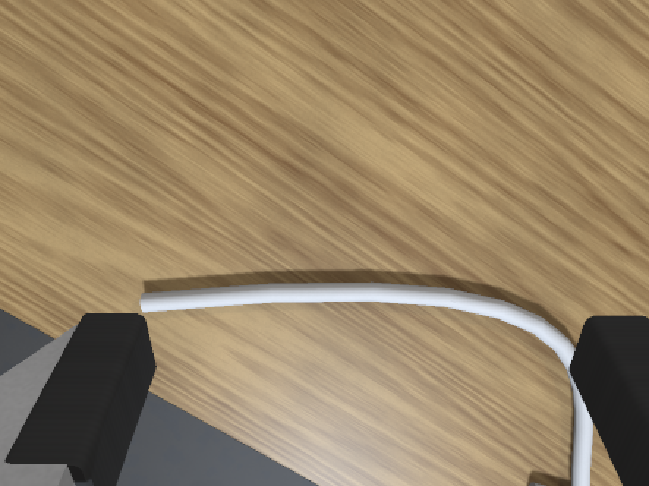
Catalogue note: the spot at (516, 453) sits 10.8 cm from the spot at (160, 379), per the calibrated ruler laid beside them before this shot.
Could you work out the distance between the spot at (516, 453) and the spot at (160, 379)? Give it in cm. The answer is 10.8 cm.
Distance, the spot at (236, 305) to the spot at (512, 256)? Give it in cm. It comes to 7.8 cm.
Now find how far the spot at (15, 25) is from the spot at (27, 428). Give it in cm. 12.1 cm
